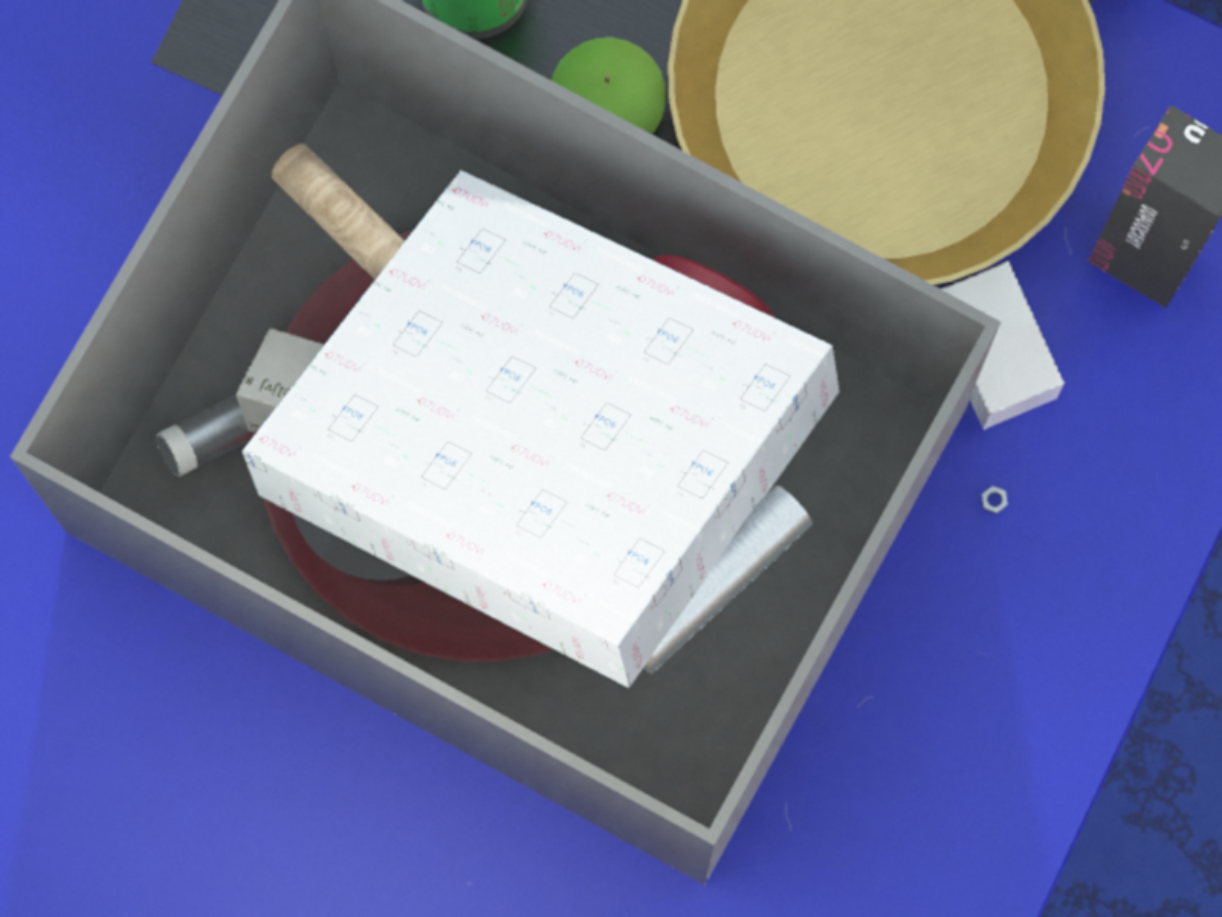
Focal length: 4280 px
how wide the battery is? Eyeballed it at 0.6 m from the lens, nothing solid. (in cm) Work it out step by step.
Distance ≈ 230.8 cm
Endpoints: (194, 415), (215, 457)
Apparent size = √((215 - 194)² + (457 - 415)²) = 47 px
Actual size = distance × apparent size / focal length = 230.8 × 47 / 4280 = 2.5 cm
